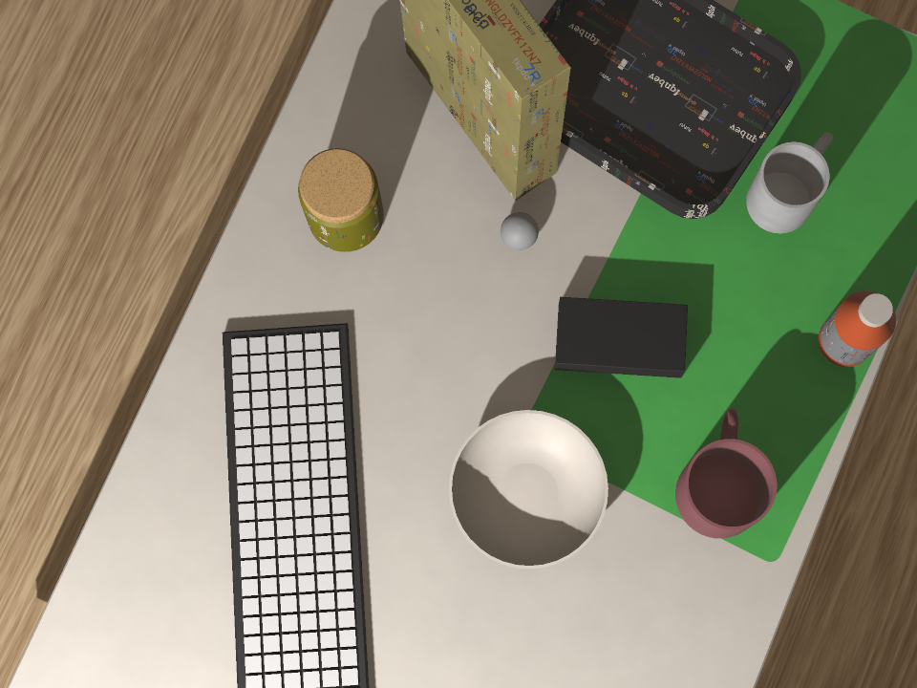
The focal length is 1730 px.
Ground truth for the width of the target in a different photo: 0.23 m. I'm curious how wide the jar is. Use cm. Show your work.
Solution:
Depth ≈ 171.0 cm
Edges: (303, 209), (379, 190)
Apparent span = √((379 − 303)² + (209 − 190)²) = 78 px
Physical span = depth × apparent span / focal length = 171.0 × 78 / 1730 = 7.7 cm
